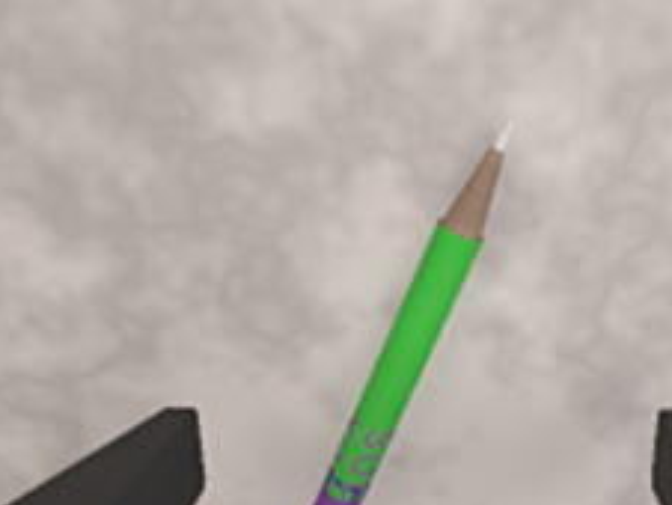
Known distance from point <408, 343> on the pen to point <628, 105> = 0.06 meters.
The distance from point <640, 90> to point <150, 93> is 0.09 meters.
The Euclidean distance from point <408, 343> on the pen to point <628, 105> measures 0.06 meters.
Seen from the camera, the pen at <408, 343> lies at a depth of 0.11 meters.
